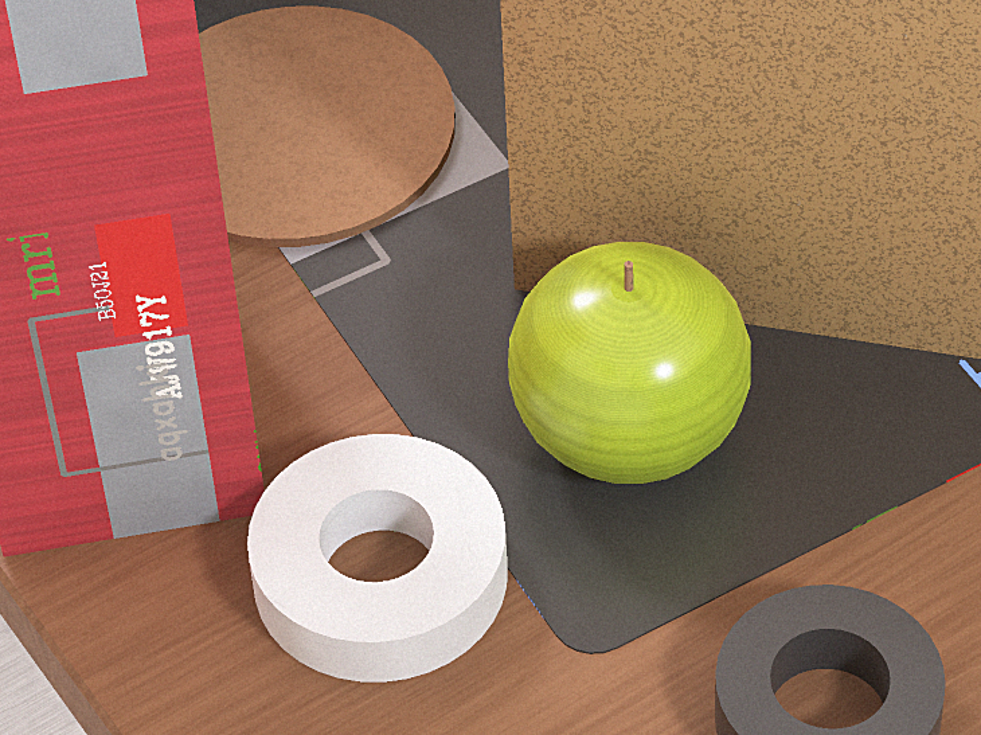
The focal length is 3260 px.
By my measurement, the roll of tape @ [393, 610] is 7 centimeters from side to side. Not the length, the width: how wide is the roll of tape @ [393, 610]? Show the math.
Real size ≈ 7.0 cm (from the question)
Answer: 7.0 cm
